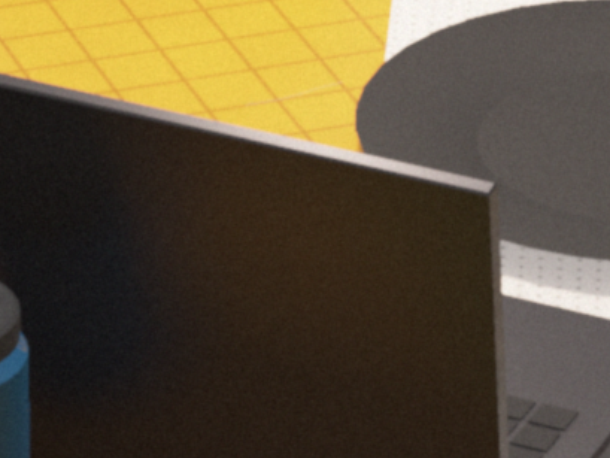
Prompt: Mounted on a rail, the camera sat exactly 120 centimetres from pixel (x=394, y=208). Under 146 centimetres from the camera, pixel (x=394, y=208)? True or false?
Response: True

